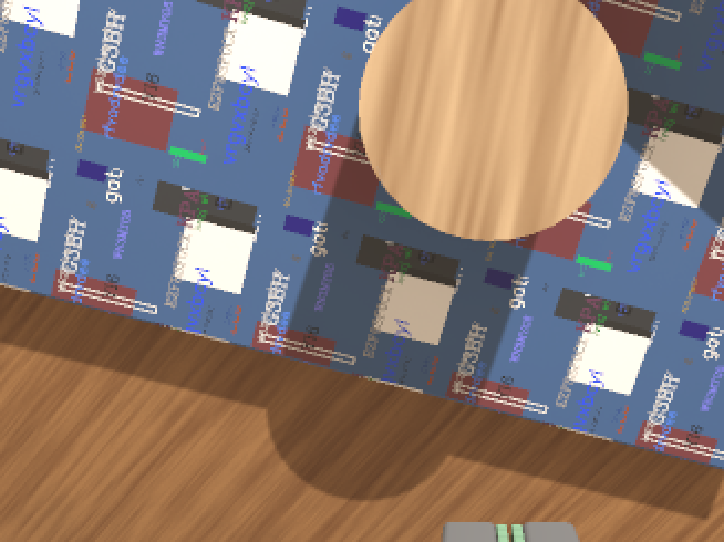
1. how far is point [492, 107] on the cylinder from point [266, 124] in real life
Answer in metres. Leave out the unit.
0.068
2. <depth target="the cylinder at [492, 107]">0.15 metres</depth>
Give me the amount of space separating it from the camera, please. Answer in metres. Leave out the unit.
0.15
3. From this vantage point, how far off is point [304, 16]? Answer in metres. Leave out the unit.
0.188
